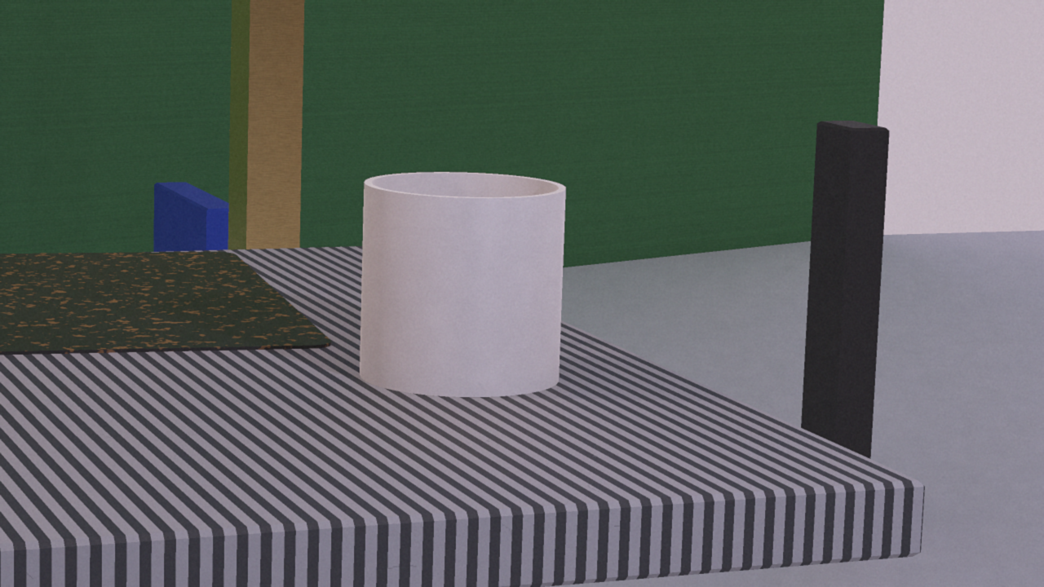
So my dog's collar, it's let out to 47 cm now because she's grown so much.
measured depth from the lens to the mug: 104.3 cm.
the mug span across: 8.2 cm.
